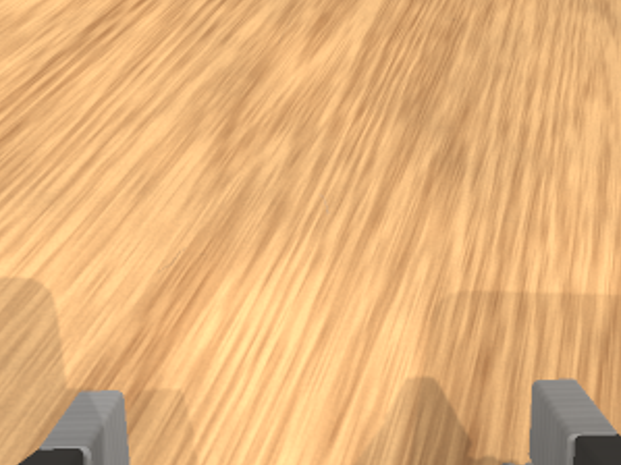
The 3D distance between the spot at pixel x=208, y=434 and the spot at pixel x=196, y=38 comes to 134mm.
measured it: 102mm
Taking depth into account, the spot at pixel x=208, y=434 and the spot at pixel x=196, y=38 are 102mm apart.
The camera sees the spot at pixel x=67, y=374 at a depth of 111mm.
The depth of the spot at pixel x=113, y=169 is 141mm.
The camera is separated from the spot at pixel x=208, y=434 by 109mm.
